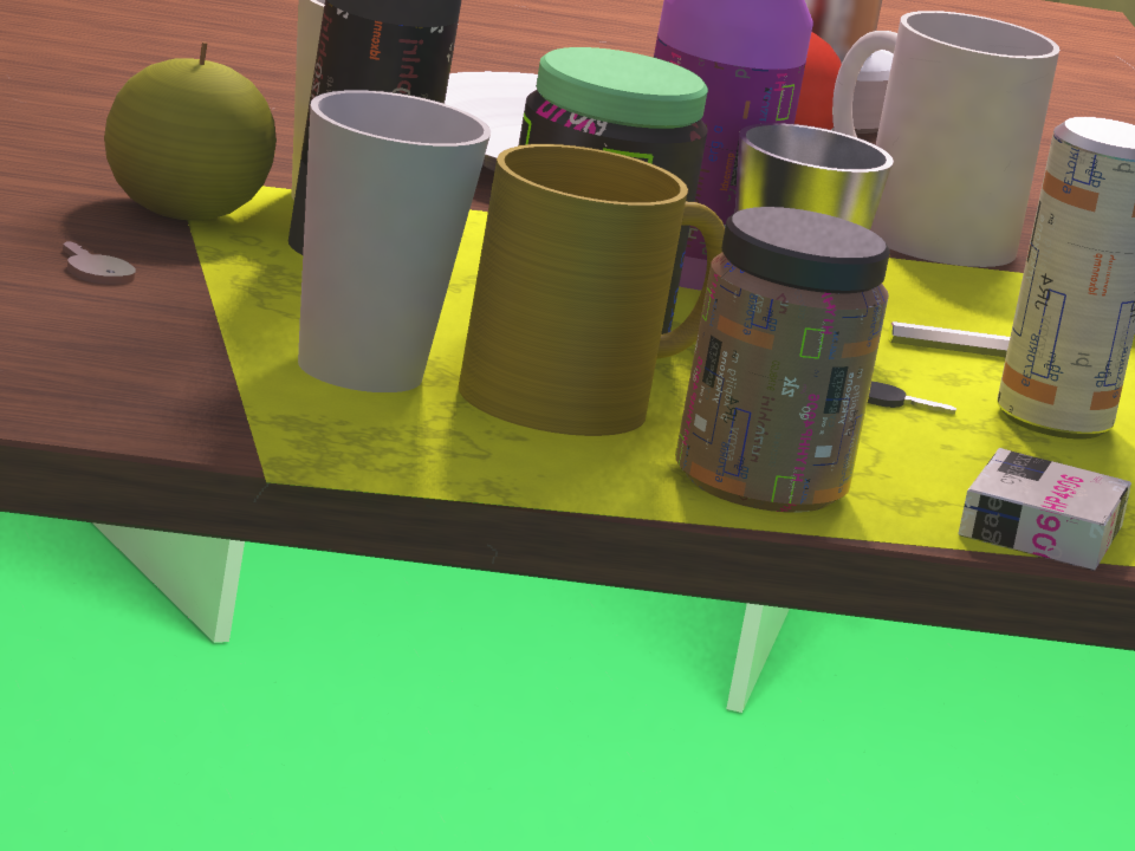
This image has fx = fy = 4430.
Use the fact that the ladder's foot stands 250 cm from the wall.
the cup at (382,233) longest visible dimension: 13 cm
